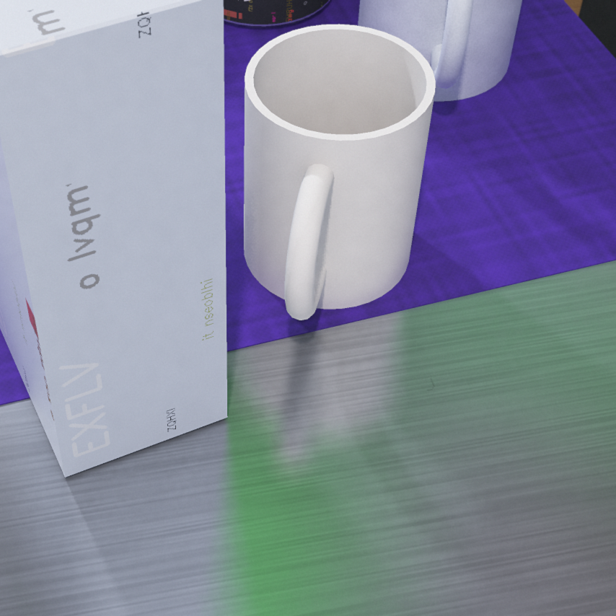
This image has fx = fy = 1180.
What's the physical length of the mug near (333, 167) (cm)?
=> around 10.6 cm
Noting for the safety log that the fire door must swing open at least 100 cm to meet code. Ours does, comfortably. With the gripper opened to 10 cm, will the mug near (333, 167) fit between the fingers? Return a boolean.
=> true
